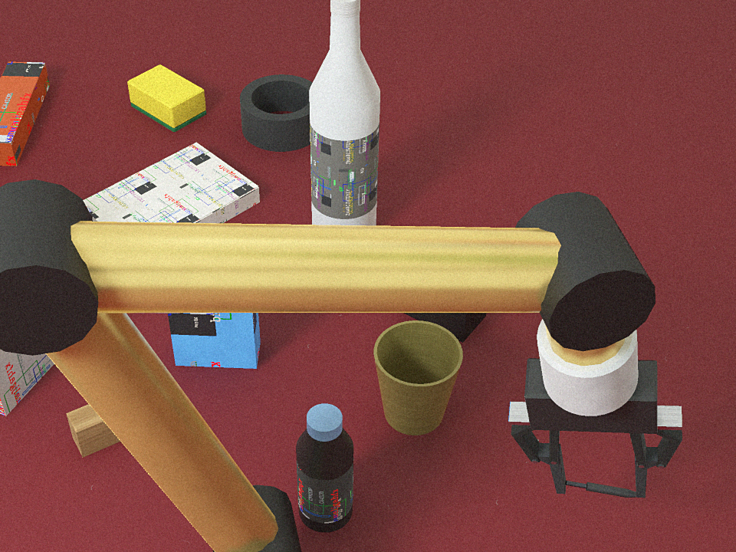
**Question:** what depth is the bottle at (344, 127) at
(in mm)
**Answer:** 1139

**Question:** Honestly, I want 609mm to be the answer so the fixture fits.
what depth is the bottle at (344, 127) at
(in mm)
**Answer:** 1139

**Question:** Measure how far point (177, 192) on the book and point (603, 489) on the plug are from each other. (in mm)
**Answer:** 630

